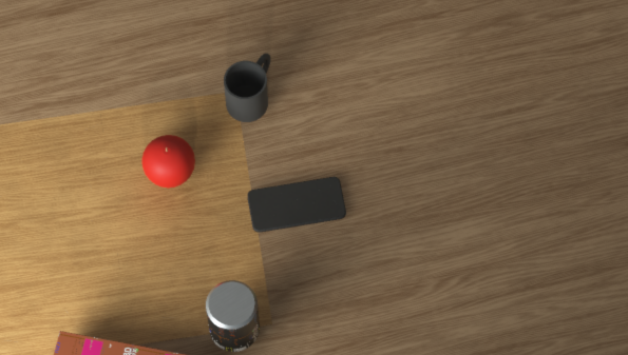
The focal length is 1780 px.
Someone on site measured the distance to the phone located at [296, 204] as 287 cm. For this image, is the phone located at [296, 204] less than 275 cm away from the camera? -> no
